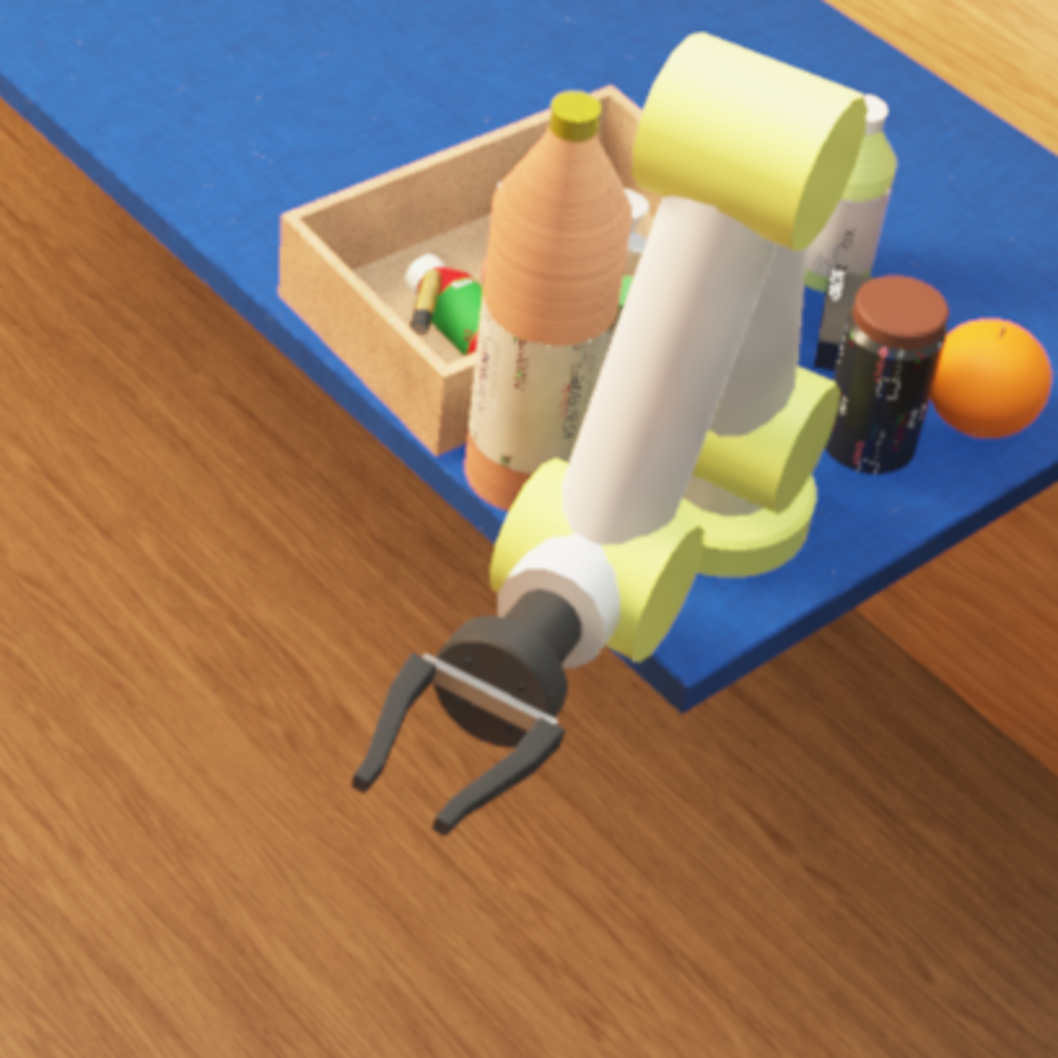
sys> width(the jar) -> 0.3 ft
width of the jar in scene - 0.3 ft
